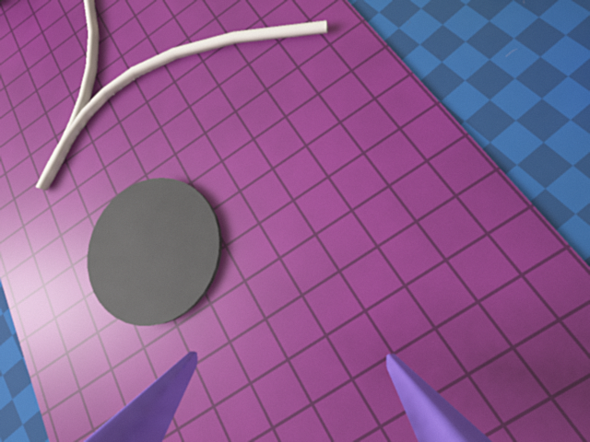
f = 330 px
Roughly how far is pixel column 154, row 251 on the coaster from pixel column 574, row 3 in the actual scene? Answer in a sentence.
My estimate is 26.1 cm.
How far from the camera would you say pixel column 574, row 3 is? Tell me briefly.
Estimated at 17.1 cm.
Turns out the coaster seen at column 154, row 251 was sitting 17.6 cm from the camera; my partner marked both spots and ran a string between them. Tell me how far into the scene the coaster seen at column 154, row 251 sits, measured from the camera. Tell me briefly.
17.6 cm.
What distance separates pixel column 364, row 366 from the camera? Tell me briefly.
Depth: 14.6 cm.
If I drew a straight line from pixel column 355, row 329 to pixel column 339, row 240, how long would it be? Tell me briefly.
4.1 cm
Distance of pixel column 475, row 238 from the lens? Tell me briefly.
Depth: 14.6 cm.
